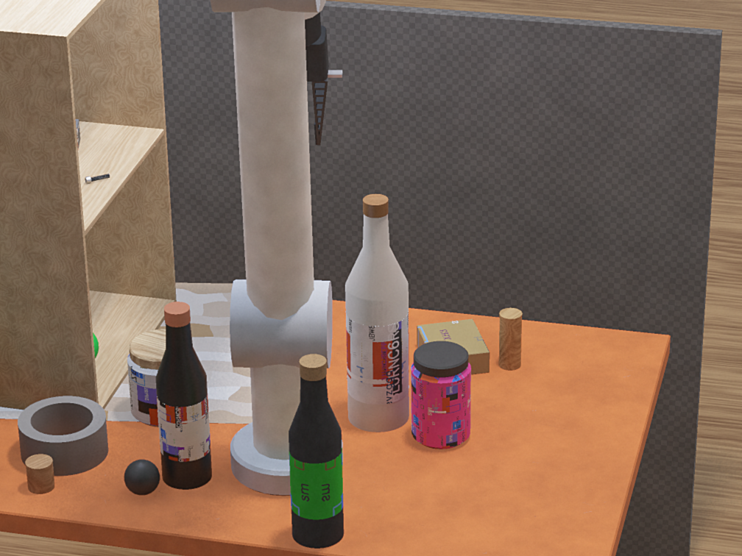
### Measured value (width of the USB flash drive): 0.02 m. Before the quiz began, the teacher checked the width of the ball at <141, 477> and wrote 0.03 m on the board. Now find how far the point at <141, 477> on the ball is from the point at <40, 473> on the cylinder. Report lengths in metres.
0.09 m

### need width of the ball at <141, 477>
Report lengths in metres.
0.03 m

